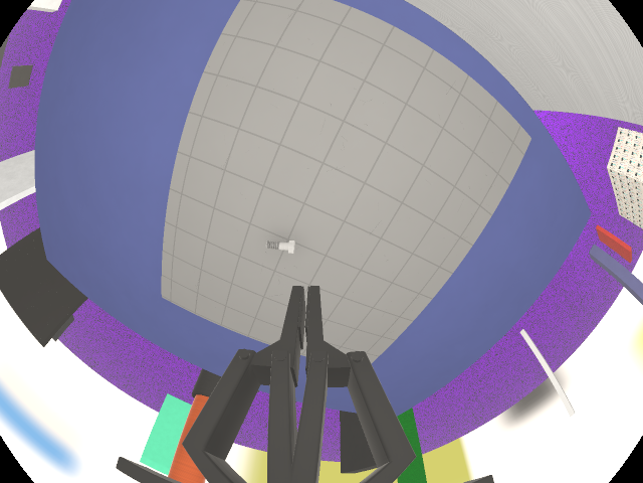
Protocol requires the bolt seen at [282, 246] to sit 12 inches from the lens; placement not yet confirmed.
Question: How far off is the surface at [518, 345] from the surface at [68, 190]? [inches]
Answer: 106.5 inches.

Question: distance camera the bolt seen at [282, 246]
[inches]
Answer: 8.9 inches.

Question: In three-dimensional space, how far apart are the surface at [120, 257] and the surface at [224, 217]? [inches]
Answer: 8.2 inches.

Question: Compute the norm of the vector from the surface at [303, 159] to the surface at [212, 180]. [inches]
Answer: 3.6 inches.

